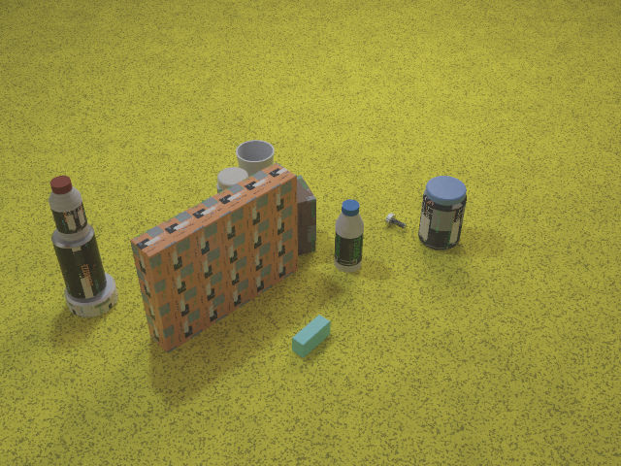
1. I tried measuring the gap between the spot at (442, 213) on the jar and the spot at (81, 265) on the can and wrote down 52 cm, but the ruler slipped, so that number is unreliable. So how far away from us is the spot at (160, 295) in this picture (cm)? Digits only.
111.5
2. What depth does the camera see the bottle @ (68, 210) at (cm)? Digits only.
112.7
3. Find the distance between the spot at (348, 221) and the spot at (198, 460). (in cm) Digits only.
46.2
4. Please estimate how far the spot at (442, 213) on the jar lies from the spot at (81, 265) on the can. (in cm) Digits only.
62
